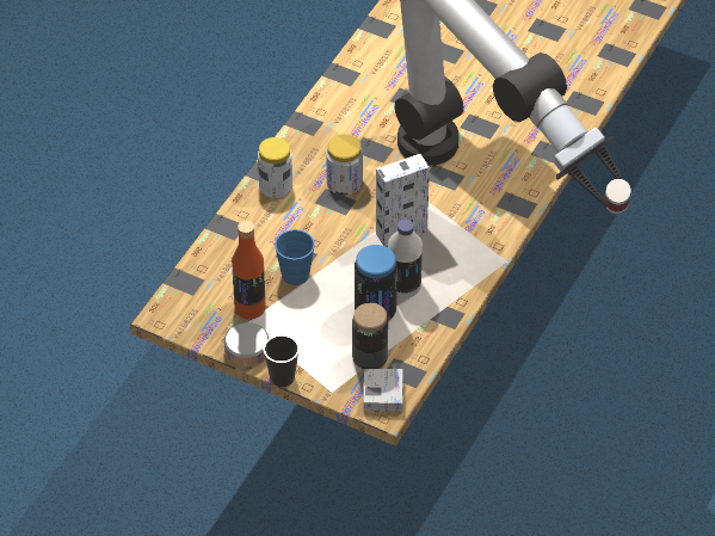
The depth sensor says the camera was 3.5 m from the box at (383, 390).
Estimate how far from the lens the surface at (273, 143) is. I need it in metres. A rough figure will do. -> 3.7 m from the camera.
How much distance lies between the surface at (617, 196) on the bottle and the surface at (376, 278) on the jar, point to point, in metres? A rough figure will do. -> It comes to 0.4 m.
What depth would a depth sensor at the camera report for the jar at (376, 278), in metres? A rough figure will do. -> The depth is 3.5 m.
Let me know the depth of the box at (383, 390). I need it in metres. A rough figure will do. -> 3.5 m, going by the figure you gave.
